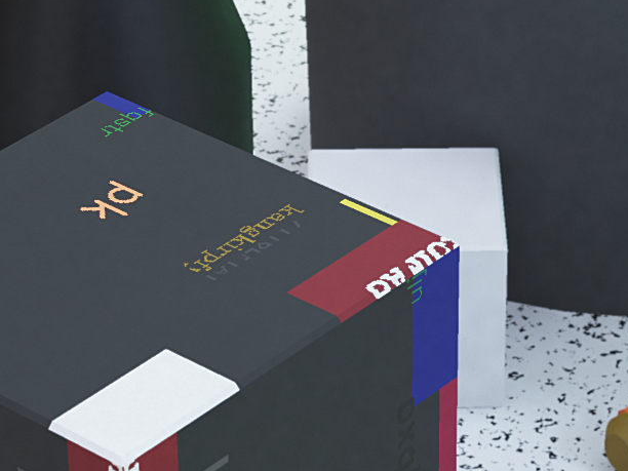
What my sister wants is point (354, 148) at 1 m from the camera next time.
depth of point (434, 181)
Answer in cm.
80.8 cm
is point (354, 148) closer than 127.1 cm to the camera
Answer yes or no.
yes
